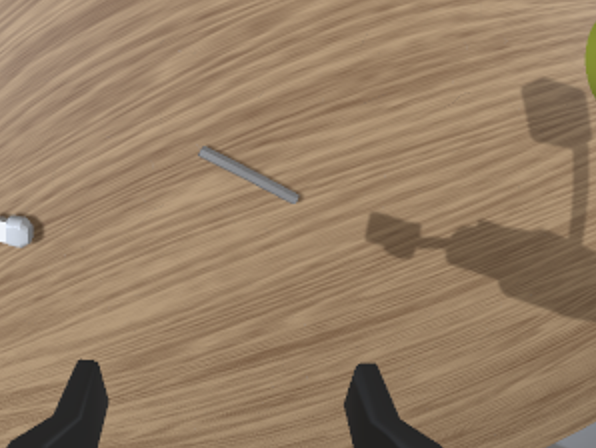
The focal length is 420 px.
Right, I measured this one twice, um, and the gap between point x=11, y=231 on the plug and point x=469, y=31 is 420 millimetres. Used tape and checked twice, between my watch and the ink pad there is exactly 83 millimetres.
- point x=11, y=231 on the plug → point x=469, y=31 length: 420 millimetres
